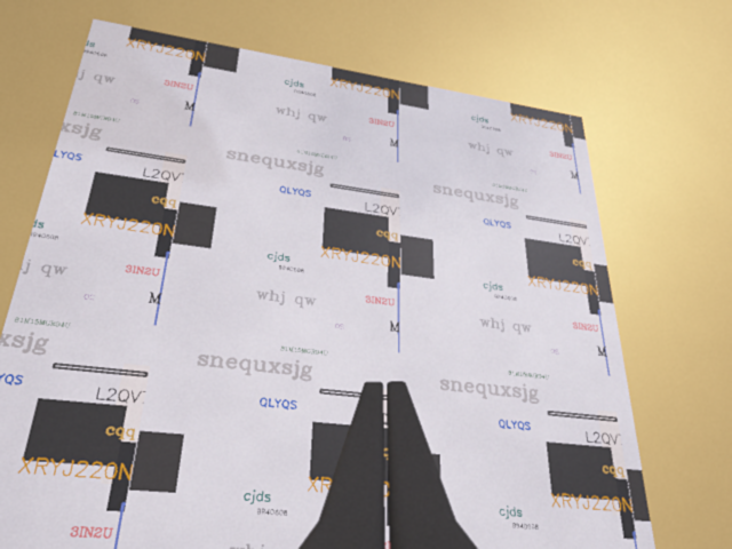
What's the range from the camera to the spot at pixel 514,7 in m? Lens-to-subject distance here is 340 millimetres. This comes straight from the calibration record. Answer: The depth is 0.34 m.
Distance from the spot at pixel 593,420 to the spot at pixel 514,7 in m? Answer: It comes to 0.211 m.
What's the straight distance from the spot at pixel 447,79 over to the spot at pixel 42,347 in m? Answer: It comes to 0.201 m.
